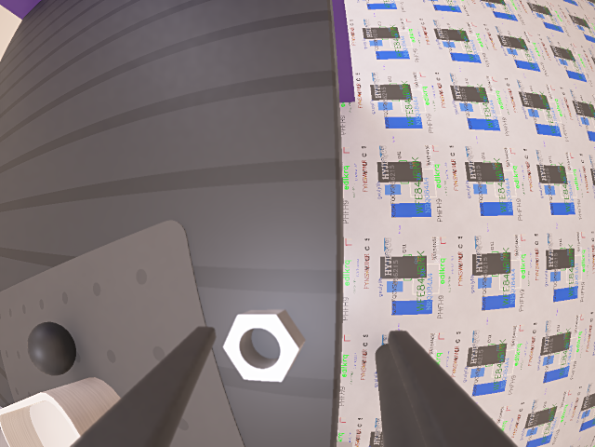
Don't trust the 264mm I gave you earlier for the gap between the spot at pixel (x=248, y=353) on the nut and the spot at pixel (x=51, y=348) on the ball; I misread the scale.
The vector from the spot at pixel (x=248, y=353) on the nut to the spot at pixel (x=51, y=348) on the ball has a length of 152mm.
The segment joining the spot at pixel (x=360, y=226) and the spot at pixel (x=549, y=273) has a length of 797mm.
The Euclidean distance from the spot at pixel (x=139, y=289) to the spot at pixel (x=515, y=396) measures 1300mm.
